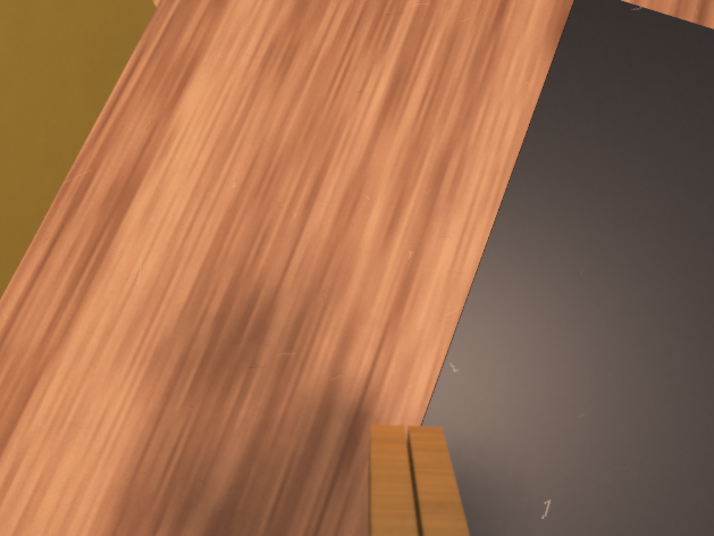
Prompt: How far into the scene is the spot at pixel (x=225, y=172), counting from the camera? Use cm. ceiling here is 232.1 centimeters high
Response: 16.6 centimeters.

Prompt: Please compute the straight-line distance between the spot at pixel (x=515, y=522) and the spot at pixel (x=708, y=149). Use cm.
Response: 15.6 centimeters.

